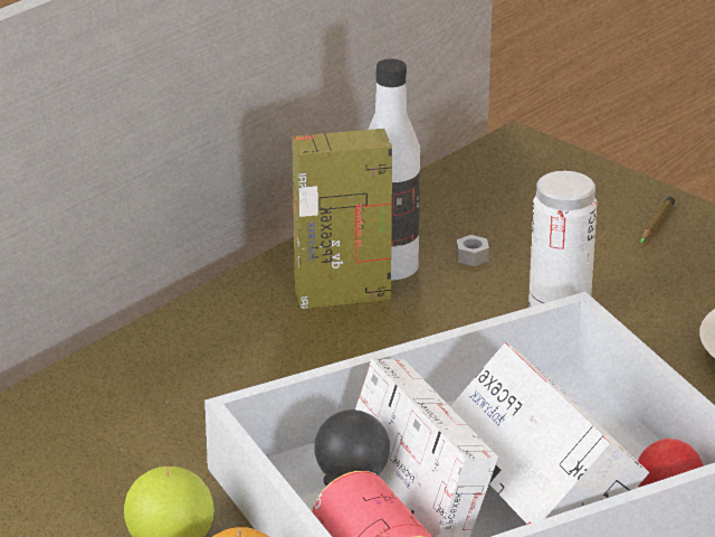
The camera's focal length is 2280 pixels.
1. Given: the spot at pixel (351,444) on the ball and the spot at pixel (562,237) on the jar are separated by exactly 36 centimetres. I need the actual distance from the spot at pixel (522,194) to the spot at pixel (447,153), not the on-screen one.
18 centimetres
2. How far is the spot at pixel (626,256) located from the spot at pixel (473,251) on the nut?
16 centimetres
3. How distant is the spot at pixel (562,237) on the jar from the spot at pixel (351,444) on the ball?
36 centimetres
